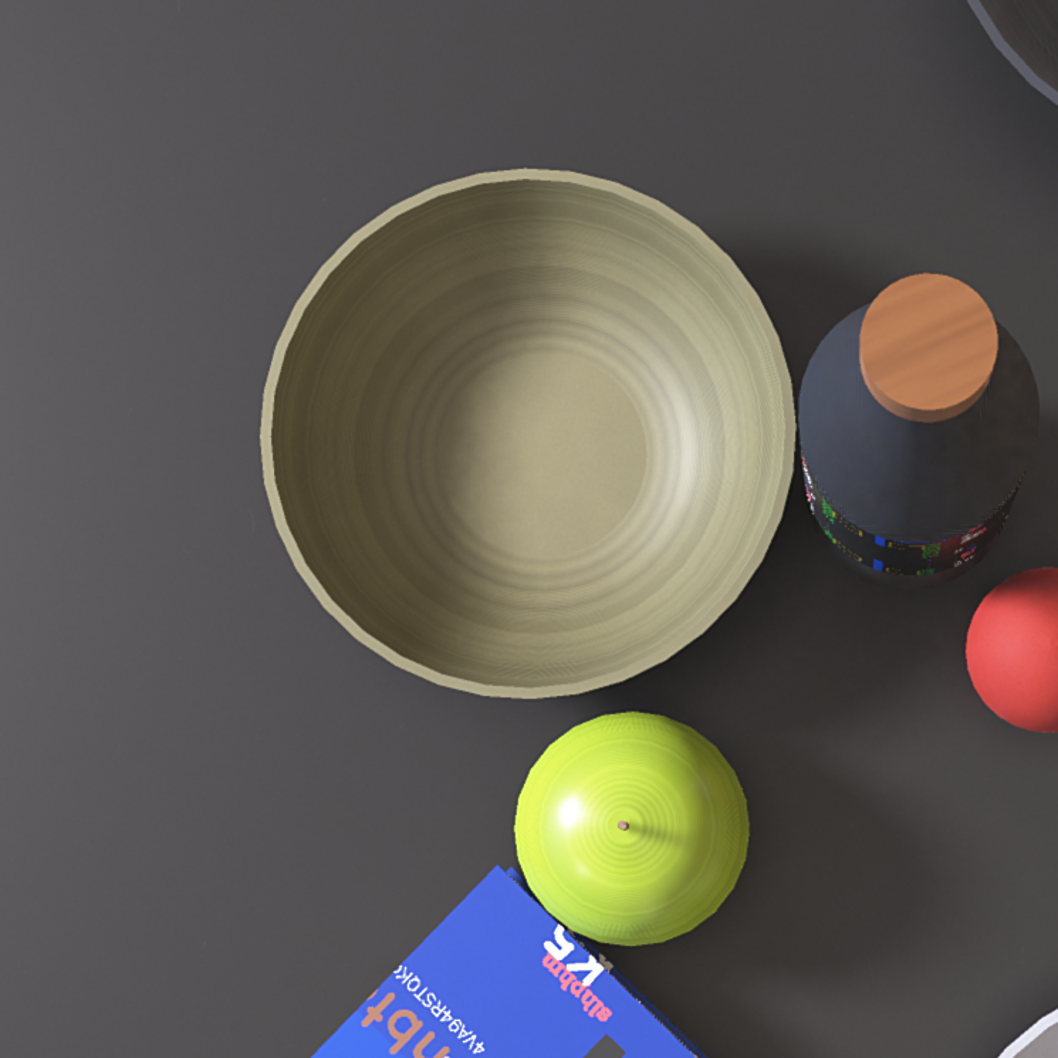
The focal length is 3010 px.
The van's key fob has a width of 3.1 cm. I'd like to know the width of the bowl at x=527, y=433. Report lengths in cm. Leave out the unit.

14.8

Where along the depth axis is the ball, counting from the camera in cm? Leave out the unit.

83.3

